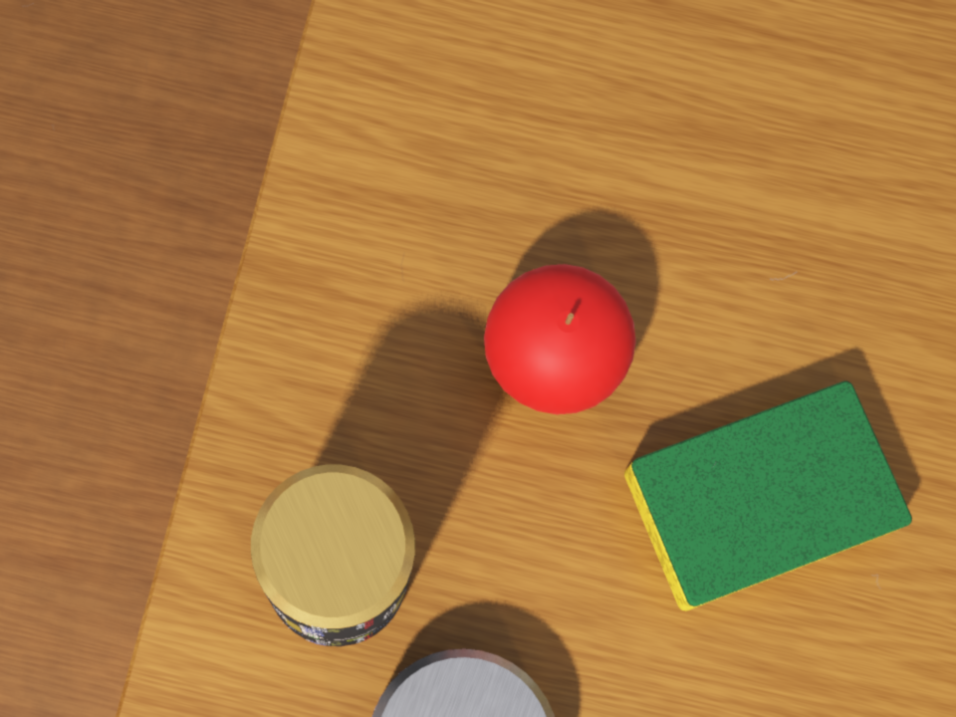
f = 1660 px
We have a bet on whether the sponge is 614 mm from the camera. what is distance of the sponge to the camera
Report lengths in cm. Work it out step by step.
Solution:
True span ≈ 11.4 cm
Edge pixels: (650, 538), (881, 450)
Span in pixels = √((881 - 650)² + (538 - 450)²) = 247 px
Depth = focal length · true span / span in pixels = 1660 · 11.4 / 247 = 76.6 cm
